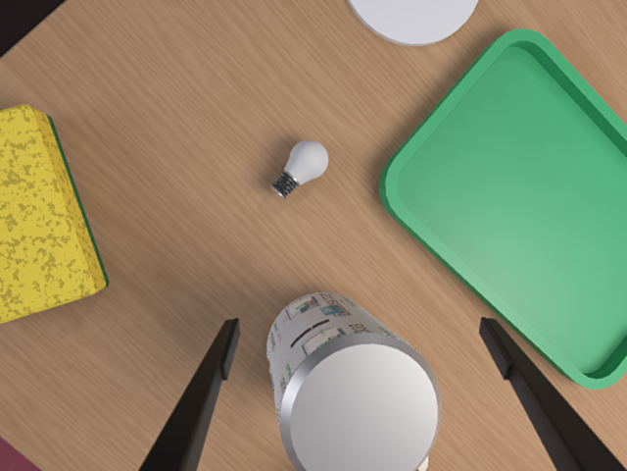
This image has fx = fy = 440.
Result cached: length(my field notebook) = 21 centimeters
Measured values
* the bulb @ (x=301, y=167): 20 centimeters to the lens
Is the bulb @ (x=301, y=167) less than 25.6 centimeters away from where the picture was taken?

yes

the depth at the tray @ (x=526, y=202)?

23.4 centimeters

